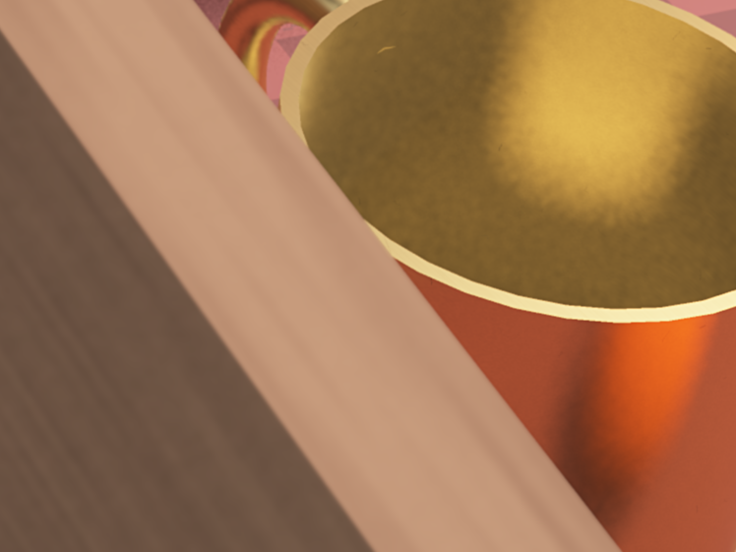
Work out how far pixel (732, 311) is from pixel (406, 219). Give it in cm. 10.2 cm
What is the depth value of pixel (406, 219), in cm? 70.1 cm
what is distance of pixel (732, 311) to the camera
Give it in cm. 61.3 cm
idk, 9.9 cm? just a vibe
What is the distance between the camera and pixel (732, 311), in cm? 61.3 cm
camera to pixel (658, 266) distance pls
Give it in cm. 69.8 cm
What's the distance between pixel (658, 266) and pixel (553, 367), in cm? 9.2 cm
